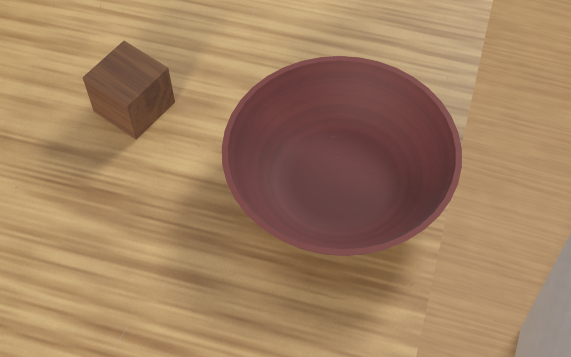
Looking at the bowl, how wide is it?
About 116 mm
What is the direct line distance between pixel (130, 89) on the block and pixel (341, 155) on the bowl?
About 115 mm
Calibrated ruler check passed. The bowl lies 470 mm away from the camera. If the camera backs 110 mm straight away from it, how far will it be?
580 mm
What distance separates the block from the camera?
About 461 mm
